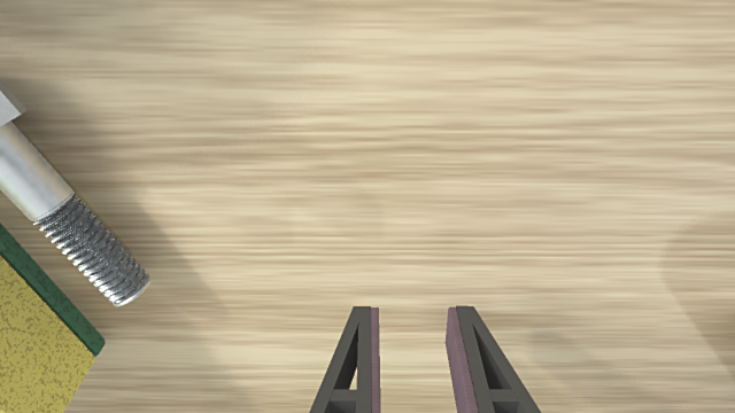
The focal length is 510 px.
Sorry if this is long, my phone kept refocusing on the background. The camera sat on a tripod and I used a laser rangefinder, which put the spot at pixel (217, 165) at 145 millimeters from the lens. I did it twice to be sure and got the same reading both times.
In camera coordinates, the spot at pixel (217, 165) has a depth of 145 millimeters.
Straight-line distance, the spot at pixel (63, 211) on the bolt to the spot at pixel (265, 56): 69 millimeters.
